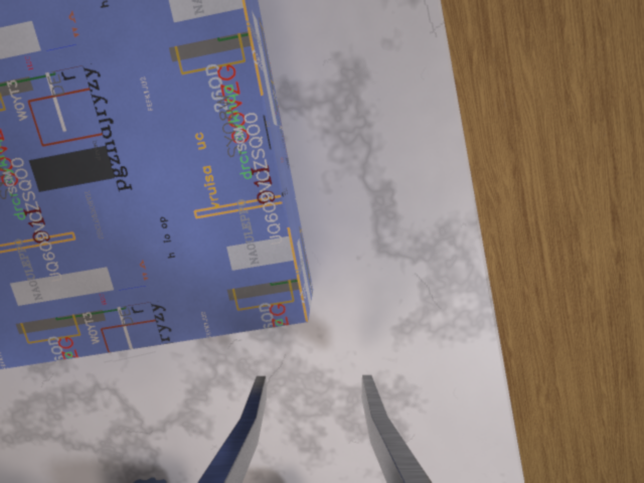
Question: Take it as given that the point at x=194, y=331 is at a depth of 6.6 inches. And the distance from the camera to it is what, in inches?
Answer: 6.6 inches

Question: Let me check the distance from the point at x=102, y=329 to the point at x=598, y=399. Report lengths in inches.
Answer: 47.6 inches

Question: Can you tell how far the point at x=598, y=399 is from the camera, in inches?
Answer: 38.8 inches

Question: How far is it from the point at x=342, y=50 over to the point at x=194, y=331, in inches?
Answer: 5.8 inches

